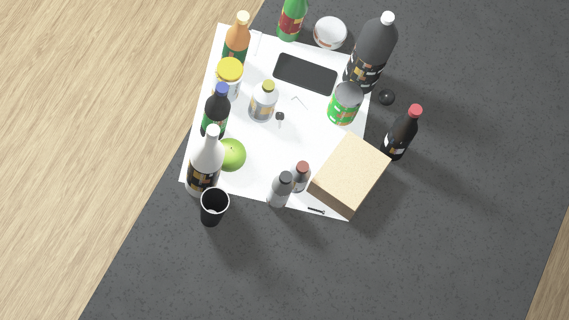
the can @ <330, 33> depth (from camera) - 2.83 m
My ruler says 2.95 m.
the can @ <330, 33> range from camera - 2.95 m
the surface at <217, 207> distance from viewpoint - 2.71 m
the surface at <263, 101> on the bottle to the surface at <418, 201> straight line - 0.48 m
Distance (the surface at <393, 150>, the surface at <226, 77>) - 0.46 m
